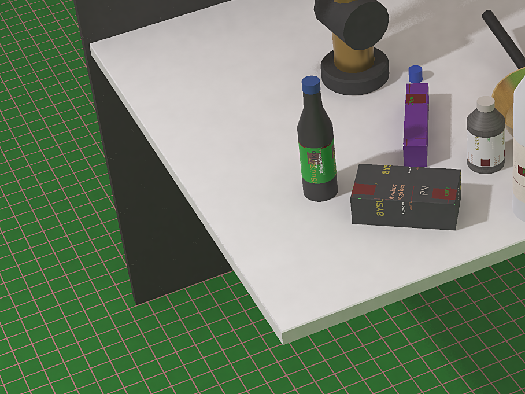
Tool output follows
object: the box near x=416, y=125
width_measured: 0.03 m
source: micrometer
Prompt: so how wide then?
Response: 0.03 m.

